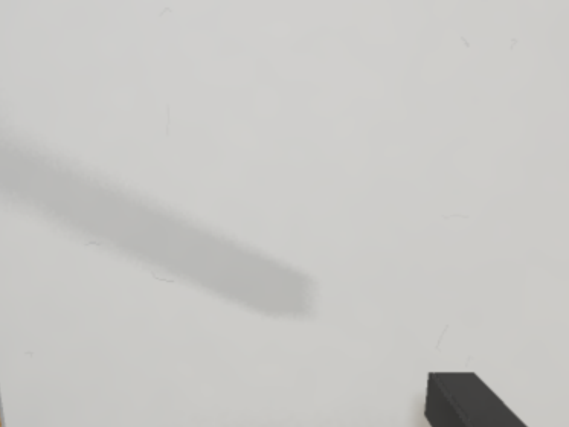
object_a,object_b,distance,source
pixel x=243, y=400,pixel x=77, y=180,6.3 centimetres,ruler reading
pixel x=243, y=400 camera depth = 12.9 centimetres
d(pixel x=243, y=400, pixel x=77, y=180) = 6.3 centimetres
